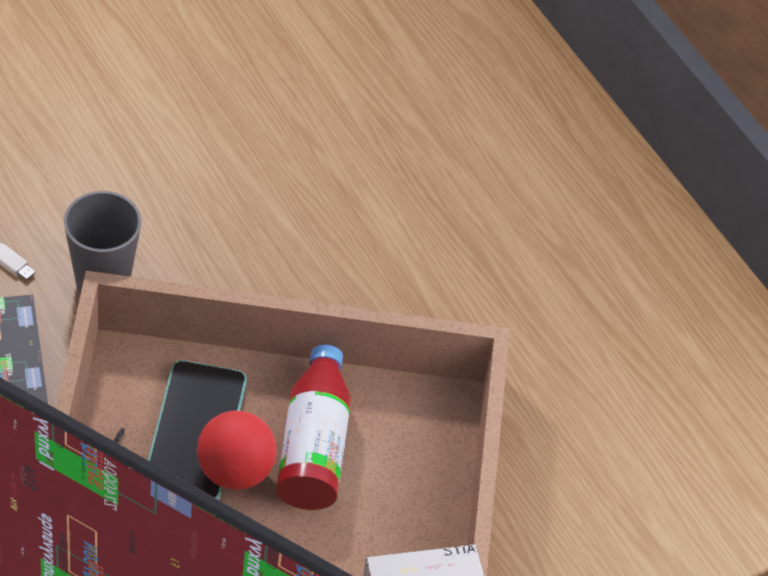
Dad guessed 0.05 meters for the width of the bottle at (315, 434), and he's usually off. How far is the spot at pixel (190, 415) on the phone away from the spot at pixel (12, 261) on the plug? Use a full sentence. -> Taking depth into account, the spot at pixel (190, 415) on the phone and the spot at pixel (12, 261) on the plug are 0.25 meters apart.
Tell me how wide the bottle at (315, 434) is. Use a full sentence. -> The span of the bottle at (315, 434) from edge to edge is 0.06 meters.
